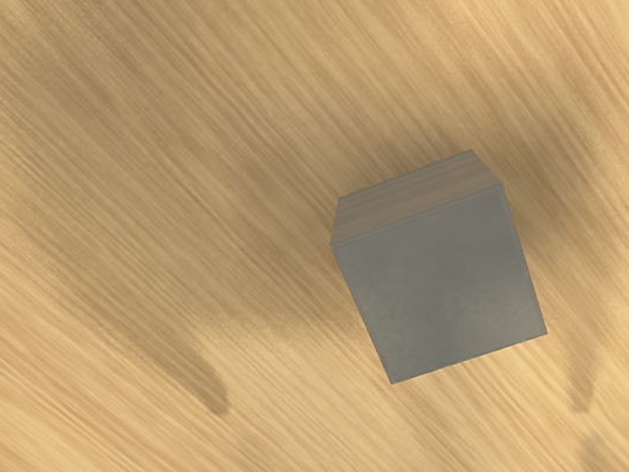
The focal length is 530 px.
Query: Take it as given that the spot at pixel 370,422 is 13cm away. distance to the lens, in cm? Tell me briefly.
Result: The camera is 13cm from the spot at pixel 370,422.
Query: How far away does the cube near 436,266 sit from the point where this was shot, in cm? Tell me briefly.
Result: 8.3cm.
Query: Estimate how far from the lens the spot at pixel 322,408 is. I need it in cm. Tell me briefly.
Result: Depth: 13cm.
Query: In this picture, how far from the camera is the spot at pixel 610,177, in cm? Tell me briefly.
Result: The camera is 10.3cm from the spot at pixel 610,177.
